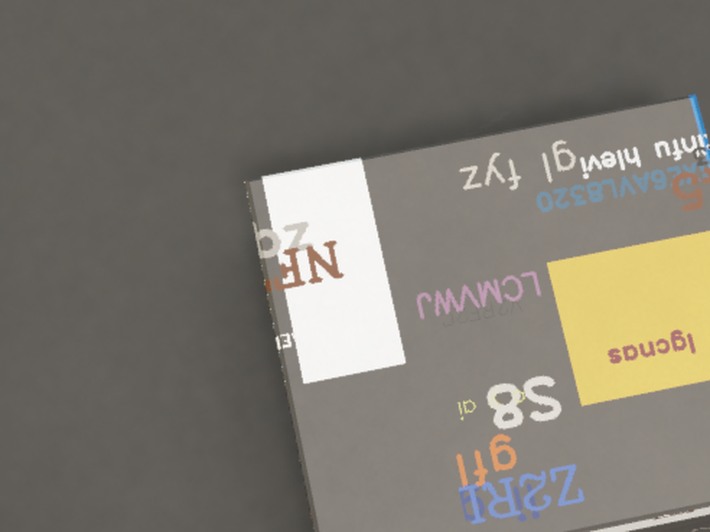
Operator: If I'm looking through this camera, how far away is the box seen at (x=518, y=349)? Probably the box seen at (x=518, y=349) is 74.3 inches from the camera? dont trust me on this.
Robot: 12.1 inches
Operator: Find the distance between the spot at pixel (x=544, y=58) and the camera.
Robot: 14.1 inches
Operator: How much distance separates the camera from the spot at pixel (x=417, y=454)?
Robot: 11.9 inches
